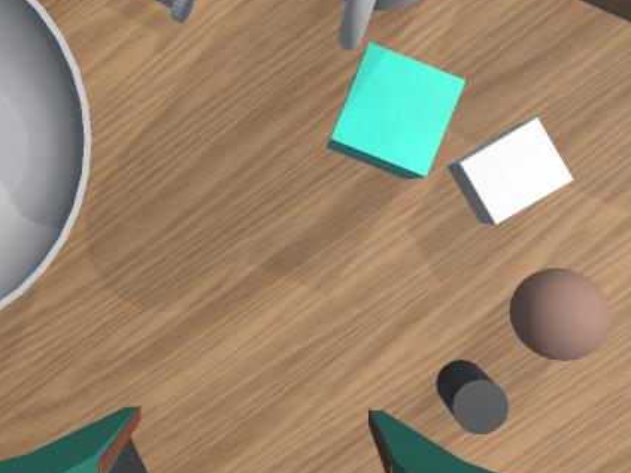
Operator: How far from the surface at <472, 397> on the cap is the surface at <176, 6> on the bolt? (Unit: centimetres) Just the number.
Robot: 23.1
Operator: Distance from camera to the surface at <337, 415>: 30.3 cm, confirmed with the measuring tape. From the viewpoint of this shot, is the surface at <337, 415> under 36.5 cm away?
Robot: yes
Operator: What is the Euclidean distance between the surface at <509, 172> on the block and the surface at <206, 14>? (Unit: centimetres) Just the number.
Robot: 17.3
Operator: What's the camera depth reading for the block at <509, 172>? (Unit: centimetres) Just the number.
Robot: 27.2
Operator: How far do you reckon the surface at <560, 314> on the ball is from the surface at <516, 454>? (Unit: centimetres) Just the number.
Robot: 9.4
